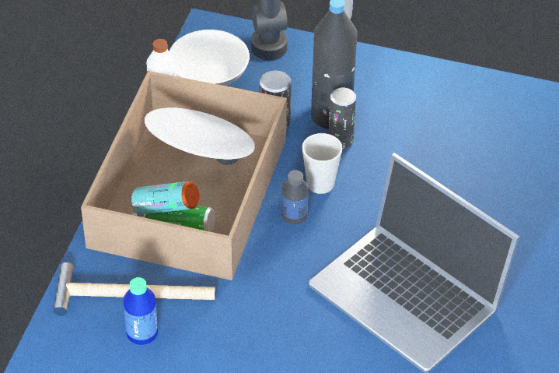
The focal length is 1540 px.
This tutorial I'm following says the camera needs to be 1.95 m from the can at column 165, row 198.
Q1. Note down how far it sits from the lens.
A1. 2.93 m

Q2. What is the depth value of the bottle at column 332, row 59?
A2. 3.12 m

